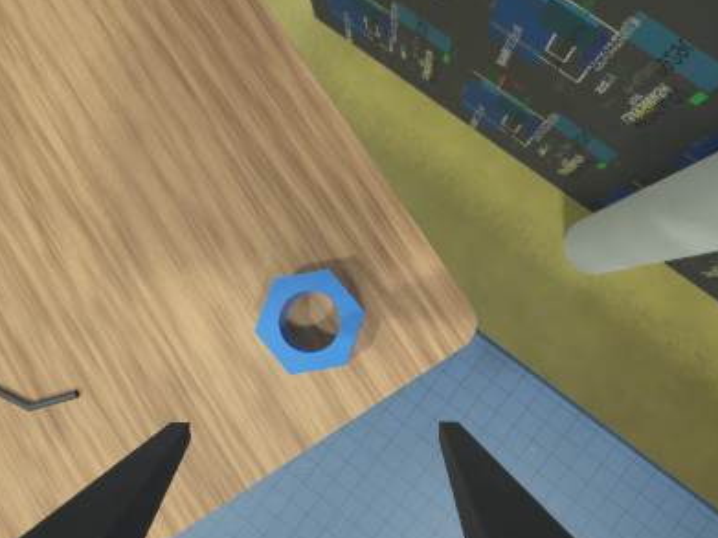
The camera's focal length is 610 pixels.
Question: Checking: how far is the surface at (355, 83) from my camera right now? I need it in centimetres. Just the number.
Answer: 101

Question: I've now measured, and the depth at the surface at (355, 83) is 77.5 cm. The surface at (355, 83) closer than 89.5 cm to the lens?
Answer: Yes

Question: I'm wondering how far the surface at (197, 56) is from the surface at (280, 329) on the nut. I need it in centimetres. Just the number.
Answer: 10.1

